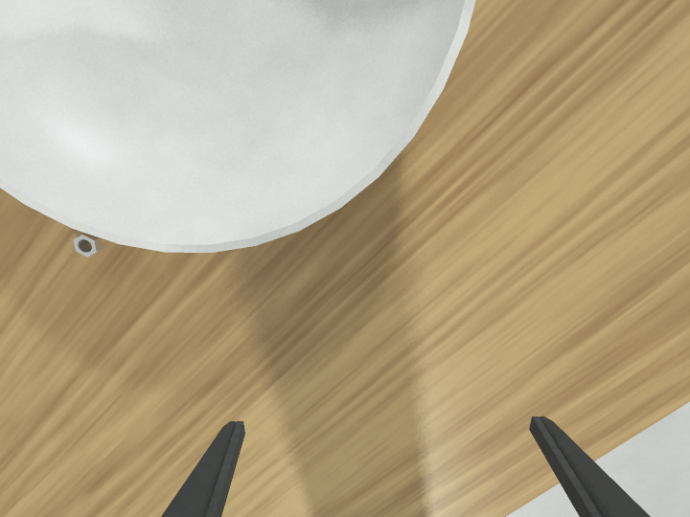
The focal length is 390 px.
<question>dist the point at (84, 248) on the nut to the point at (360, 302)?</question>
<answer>134 millimeters</answer>
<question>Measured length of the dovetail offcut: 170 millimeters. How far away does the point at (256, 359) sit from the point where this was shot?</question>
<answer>208 millimeters</answer>
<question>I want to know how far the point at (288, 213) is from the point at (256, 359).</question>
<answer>100 millimeters</answer>
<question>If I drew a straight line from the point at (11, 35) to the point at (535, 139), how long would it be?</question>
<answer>206 millimeters</answer>
